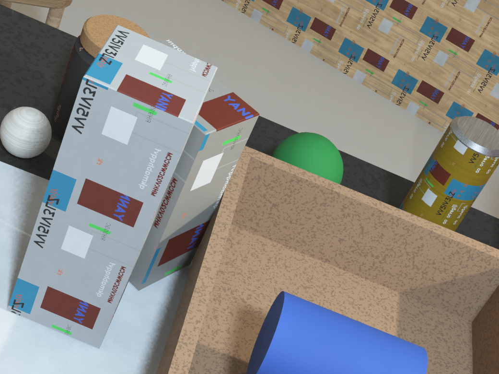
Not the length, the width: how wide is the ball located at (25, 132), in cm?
Around 4.2 cm.
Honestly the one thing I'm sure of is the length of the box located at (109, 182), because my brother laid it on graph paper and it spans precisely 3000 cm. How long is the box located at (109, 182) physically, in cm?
I think there's been a mix-up: it looks like 22 cm, not 3000 cm.
